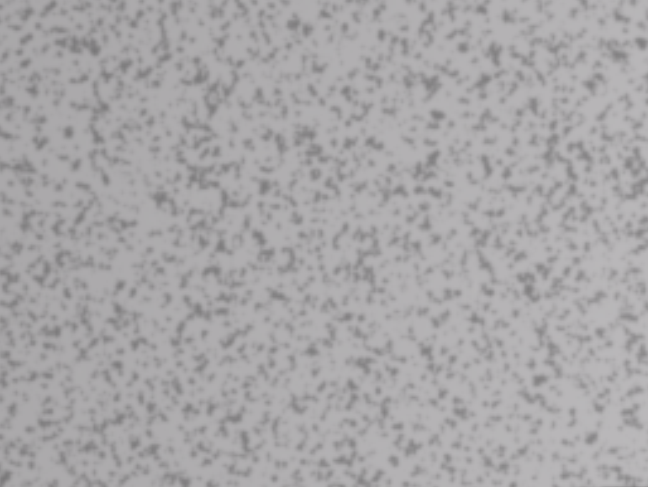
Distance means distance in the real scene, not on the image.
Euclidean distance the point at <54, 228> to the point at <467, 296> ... 3.9 inches
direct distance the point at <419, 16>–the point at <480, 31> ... 0.6 inches
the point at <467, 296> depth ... 14.4 inches
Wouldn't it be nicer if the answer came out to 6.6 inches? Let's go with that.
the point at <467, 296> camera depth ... 14.4 inches
